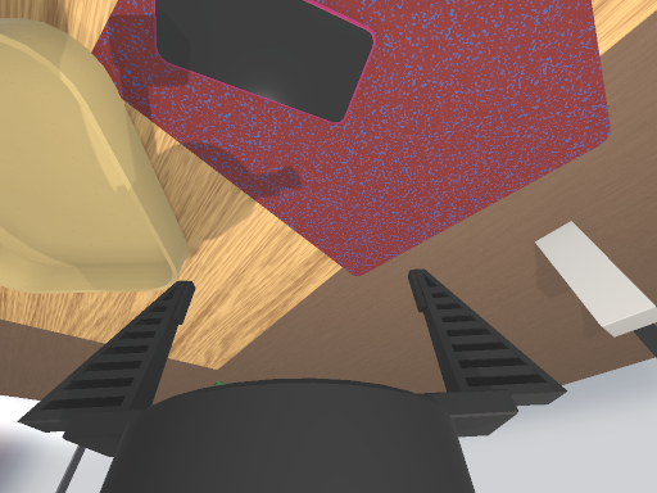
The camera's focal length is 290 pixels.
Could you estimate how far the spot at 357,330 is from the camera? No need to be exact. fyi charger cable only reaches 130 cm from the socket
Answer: 234 cm.
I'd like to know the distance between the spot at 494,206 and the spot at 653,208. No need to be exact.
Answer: 89 cm.
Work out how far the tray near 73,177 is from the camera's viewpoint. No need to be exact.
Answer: 27 cm.
